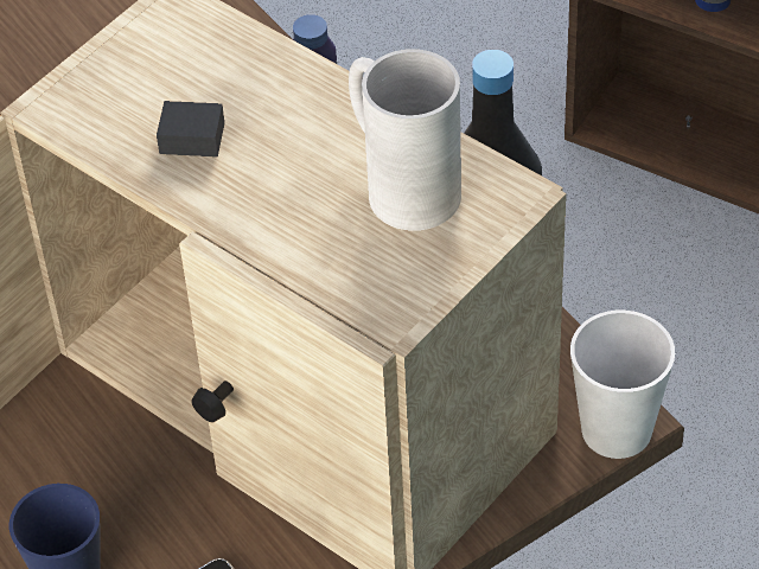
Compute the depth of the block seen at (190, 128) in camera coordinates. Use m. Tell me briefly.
The camera sees the block seen at (190, 128) at a depth of 1.6 metres.

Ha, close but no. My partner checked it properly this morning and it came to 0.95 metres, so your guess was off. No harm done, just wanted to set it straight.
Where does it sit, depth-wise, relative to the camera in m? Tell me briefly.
The range from the camera to the block seen at (190, 128) is 0.95 metres.

